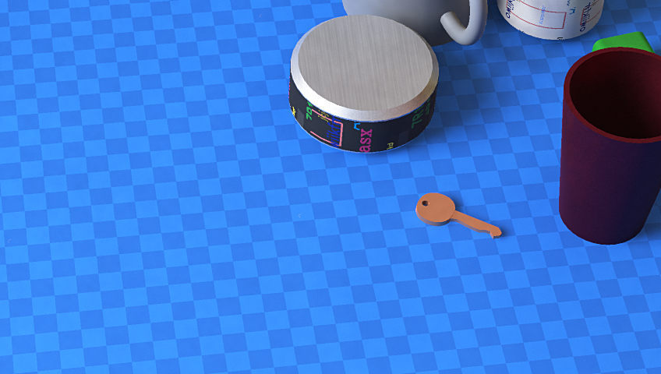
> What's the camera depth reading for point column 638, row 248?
1124 mm
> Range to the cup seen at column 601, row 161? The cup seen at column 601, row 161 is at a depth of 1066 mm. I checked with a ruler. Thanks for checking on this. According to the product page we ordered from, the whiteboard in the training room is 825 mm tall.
1066 mm
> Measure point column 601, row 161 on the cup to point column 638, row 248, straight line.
81 mm
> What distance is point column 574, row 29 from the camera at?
1217 mm
